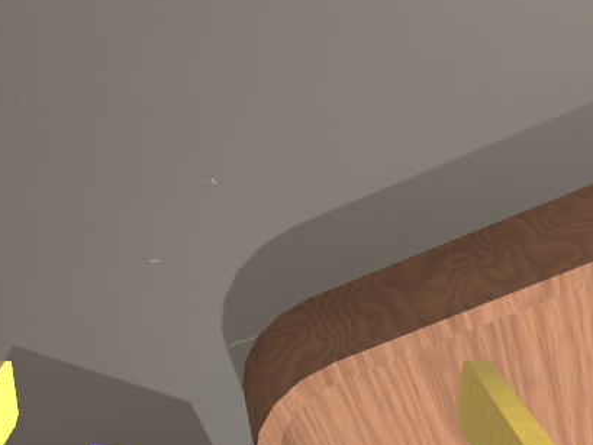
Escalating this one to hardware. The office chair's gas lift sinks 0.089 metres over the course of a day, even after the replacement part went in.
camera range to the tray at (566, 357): 0.22 metres
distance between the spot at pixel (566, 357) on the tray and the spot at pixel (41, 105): 0.18 metres
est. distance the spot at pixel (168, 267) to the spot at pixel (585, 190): 0.12 metres
